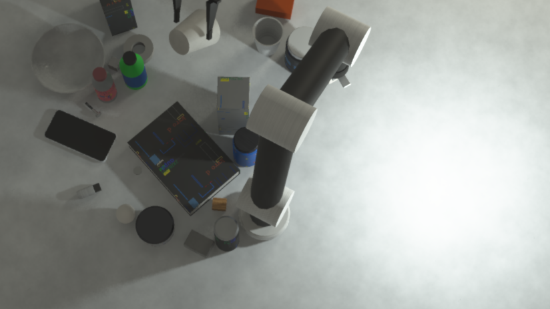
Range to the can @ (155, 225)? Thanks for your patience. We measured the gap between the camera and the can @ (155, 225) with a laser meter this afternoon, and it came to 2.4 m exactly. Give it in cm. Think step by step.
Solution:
Depth ~ 240.0 cm (from the question)
No estimate is needed, so the answer is 240.0 cm.
